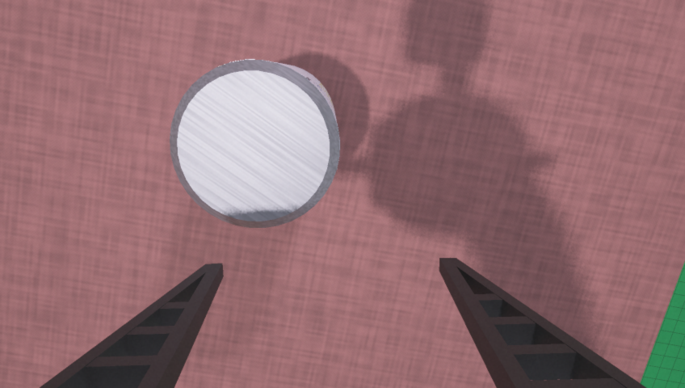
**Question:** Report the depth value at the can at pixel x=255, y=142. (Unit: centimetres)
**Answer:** roughly 19.7 centimeters

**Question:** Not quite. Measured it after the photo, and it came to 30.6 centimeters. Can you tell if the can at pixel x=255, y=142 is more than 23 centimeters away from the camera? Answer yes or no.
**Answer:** yes

